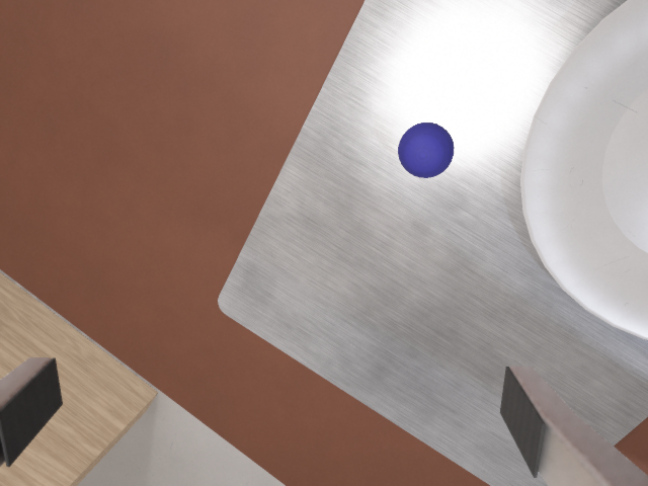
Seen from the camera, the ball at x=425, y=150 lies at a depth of 35.1cm.
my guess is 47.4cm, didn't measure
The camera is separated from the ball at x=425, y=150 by 35.1cm.
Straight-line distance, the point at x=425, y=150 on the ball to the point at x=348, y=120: 7.7cm.
